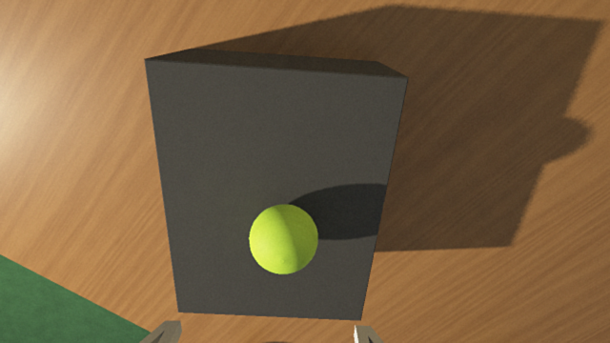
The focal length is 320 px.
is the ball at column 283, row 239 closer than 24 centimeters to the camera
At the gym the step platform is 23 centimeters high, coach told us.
Yes.
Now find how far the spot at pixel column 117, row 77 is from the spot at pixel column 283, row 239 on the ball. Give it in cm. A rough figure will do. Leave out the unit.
20
